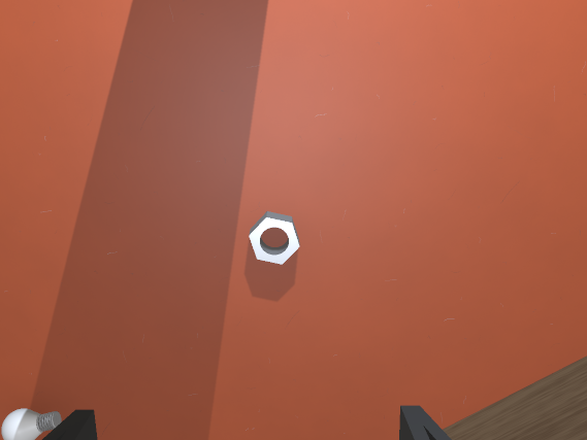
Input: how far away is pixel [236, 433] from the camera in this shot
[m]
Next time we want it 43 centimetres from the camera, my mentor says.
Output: It's roughly 0.448 metres from the lens.
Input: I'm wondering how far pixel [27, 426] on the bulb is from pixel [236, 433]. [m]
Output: 0.167 metres
